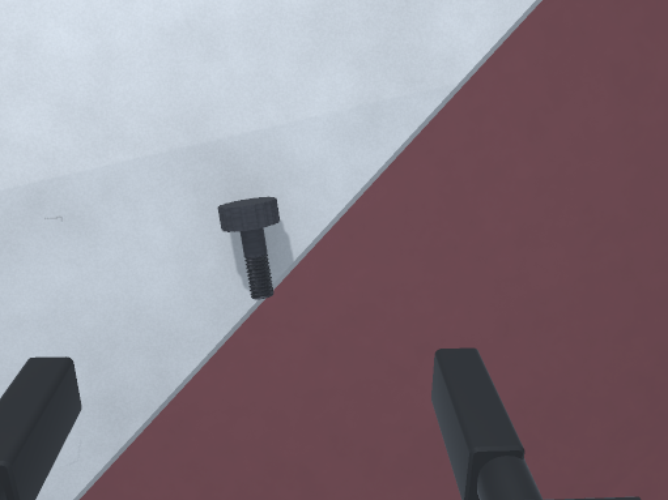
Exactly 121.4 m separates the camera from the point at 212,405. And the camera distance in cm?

Roughly 121.4 cm. The 121.4 m figure must have the wrong number or unit.

